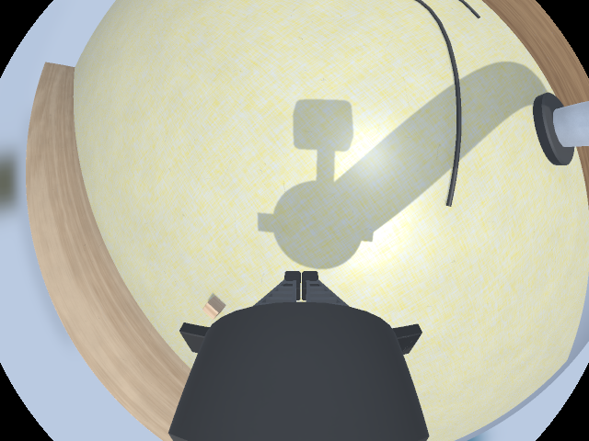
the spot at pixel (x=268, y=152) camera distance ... 7 inches
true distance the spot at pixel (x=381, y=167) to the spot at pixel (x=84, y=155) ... 24.3 inches
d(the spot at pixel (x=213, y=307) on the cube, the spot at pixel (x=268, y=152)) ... 7.2 inches
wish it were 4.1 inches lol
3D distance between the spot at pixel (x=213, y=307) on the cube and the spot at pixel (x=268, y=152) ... 7.2 inches
